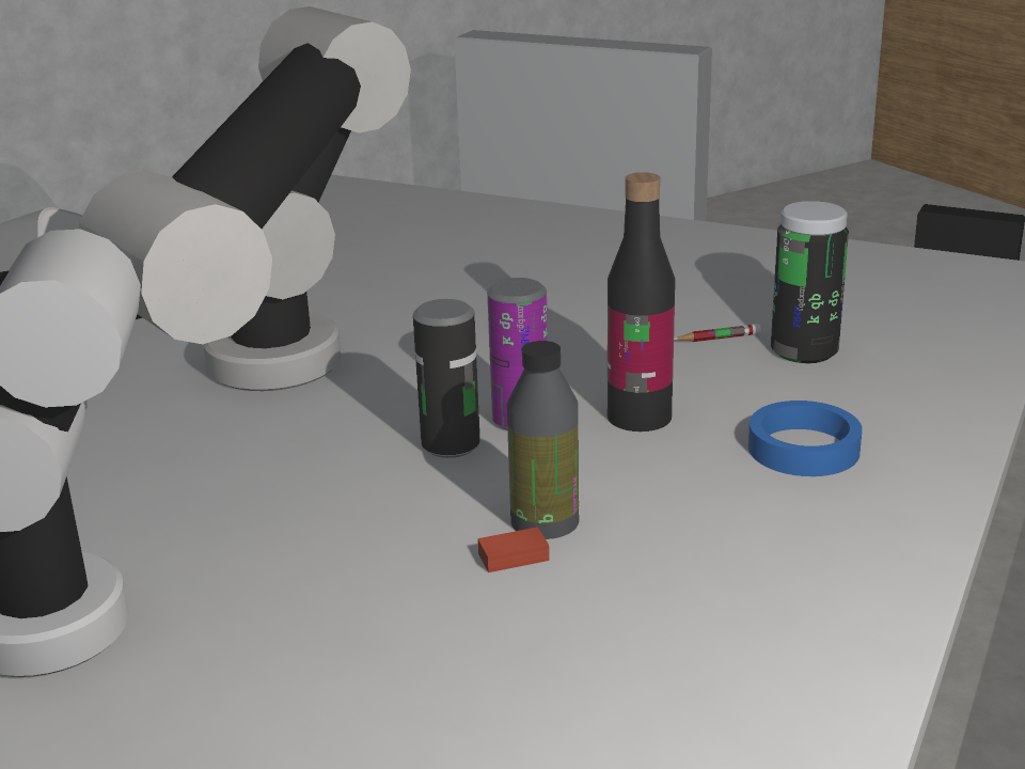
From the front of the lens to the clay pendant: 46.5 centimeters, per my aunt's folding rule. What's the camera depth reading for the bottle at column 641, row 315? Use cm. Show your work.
Physical size ≈ 5.8 cm
Opposite edges: (608, 301), (674, 301)
Size in pixels = 674 − 608 = 66 px
Focal length ≈ 1360 px
Distance = focal length × physical size / size in pixels = 1360 × 5.8 / 66 = 119.5 cm
